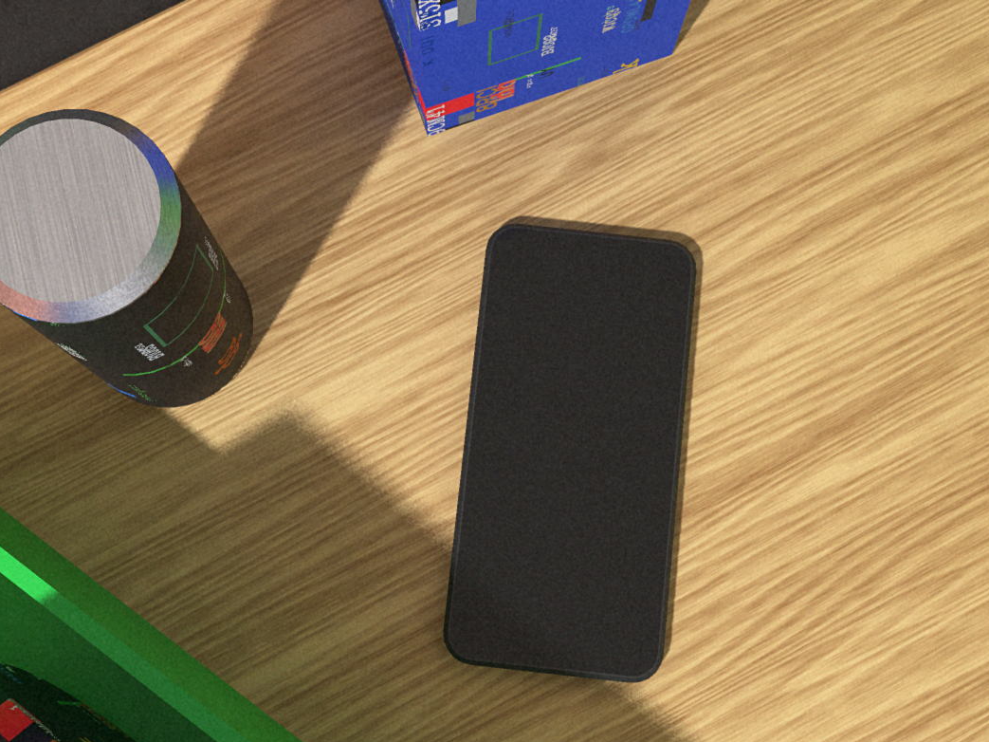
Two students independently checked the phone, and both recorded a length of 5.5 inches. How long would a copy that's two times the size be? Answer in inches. Going by the figure you gave, it's 11 inches.
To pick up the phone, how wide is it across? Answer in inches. 2.6 inches wide.
